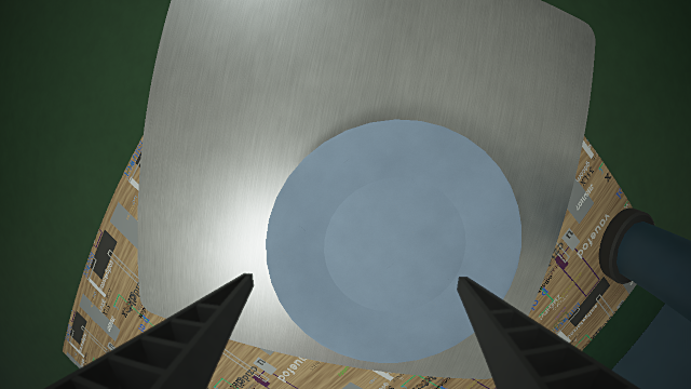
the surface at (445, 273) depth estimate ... 30 centimetres.
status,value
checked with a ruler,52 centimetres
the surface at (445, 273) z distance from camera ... 52 centimetres.
